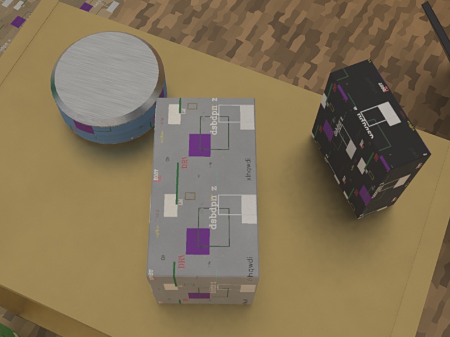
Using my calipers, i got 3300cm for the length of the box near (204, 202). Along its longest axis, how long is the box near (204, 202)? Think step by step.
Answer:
3300cm can't be right, so I'll go by the picture.
Depth ≈ 37.7 cm
Edges: (203, 98), (203, 303)
Size in the image = 303 − 98 = 205 px
Focal length ≈ 580 px
Actual size = depth × size in the image ÷ focal length = 37.7 × 205 ÷ 580 = 13.3 cm
